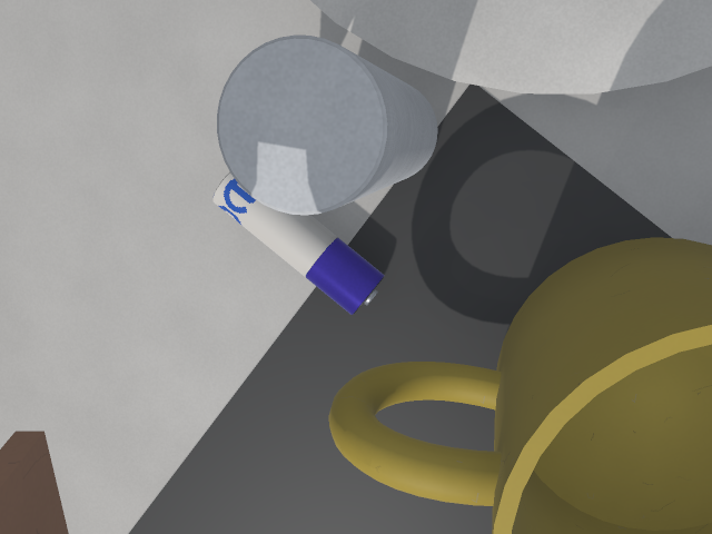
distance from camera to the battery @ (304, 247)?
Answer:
Approximately 18.4 cm
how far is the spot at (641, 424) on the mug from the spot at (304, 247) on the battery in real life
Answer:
Approximately 10.3 cm
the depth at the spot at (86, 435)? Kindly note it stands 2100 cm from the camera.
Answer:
That 2100 cm doesn't fit this picture. I'd estimate 22.6 cm.
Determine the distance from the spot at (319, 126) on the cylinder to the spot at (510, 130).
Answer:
Approximately 9 cm
